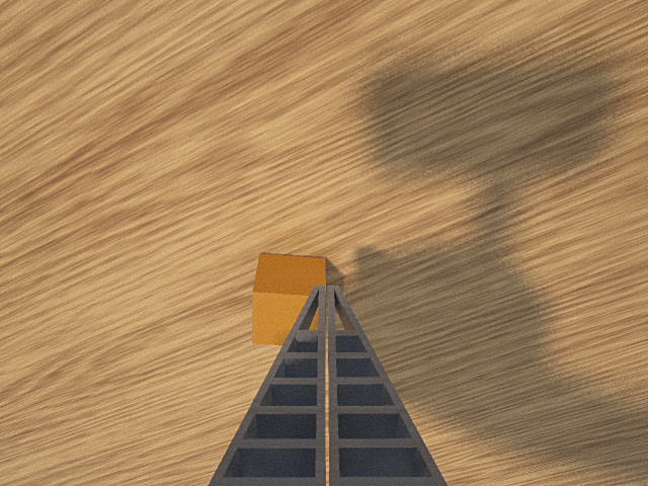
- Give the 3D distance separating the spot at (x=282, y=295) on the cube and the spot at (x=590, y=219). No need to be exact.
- Roughly 11 cm in a straight line.
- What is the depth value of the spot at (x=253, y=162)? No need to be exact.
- The spot at (x=253, y=162) sits about 15 cm away.
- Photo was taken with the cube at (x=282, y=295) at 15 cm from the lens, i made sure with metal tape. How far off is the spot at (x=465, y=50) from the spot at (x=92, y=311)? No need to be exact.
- I get 17 cm.
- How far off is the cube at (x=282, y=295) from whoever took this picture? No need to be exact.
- It's 15 cm, as stated.
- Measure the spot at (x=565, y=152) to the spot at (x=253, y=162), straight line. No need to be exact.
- 10 cm
